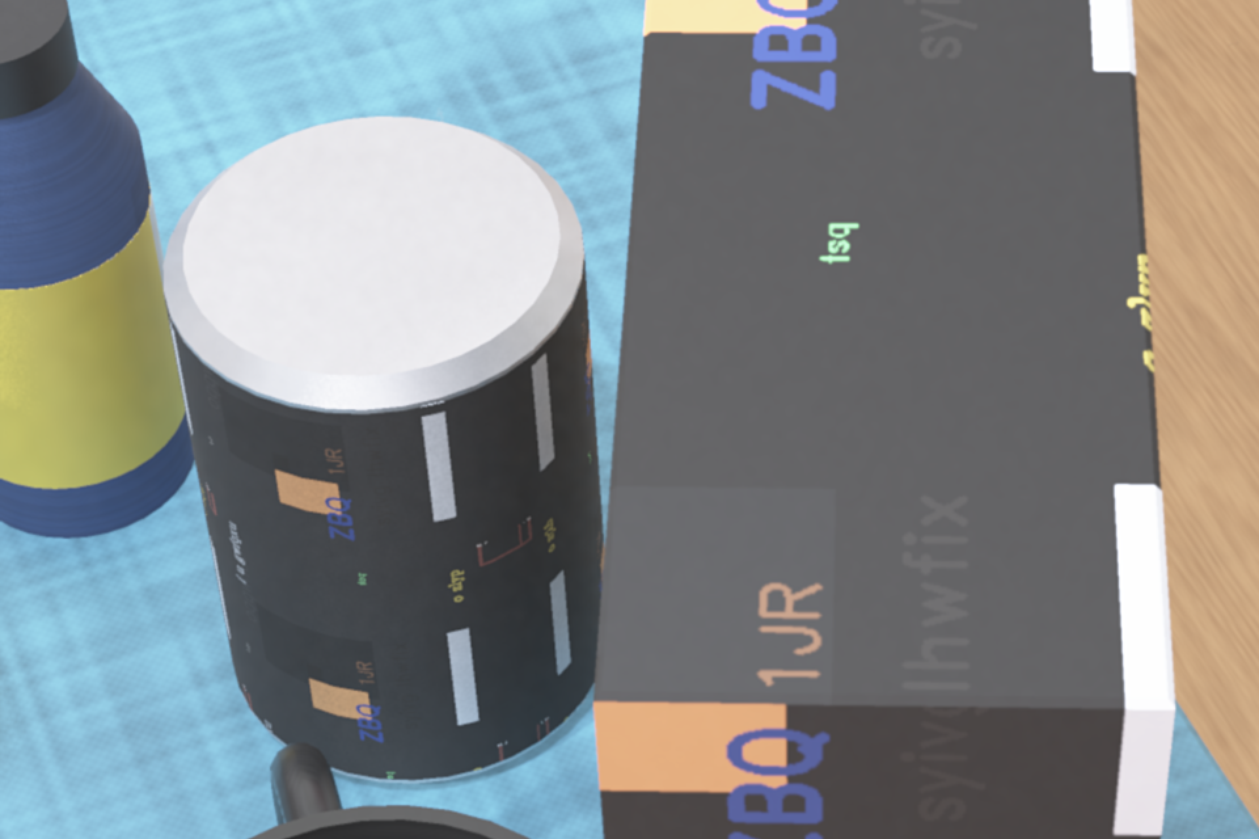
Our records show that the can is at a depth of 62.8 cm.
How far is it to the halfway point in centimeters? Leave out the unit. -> 31.4
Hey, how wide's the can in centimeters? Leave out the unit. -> 7.2
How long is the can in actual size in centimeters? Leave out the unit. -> 12.6
